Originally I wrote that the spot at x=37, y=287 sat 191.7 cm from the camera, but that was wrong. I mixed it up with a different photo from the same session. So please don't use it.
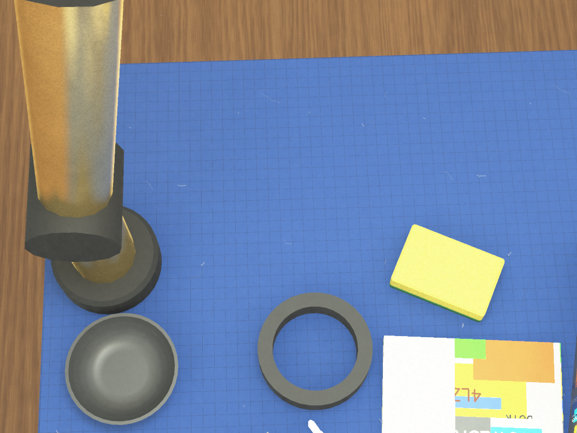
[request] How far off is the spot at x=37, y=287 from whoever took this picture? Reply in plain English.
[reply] Seen from the camera, the spot at x=37, y=287 lies at a depth of 197.2 cm.
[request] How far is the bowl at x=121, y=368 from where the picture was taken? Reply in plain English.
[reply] The camera is separated from the bowl at x=121, y=368 by 100.3 cm.
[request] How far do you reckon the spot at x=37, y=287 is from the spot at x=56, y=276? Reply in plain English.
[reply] The Euclidean distance from the spot at x=37, y=287 to the spot at x=56, y=276 measures 100 cm.
